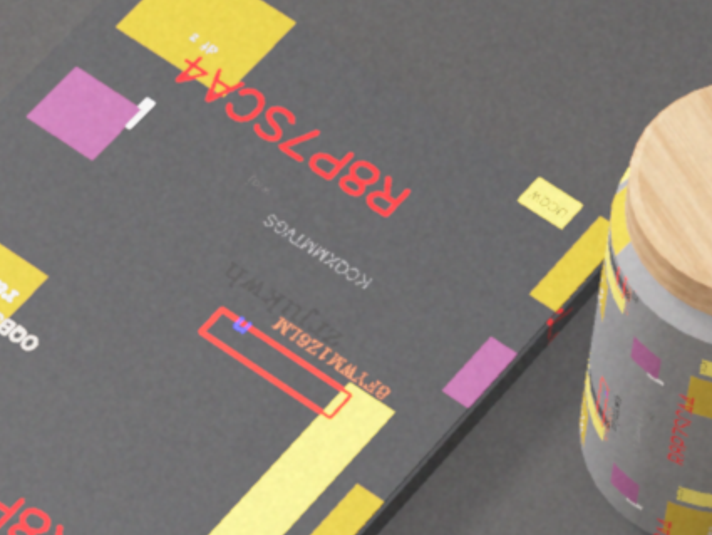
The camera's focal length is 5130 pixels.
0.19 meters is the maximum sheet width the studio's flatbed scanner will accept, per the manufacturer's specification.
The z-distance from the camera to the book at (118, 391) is 1.29 meters.
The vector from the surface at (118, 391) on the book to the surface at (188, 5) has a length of 0.12 meters.
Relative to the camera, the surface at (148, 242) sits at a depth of 1.31 meters.
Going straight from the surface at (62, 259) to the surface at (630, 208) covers 0.18 meters.
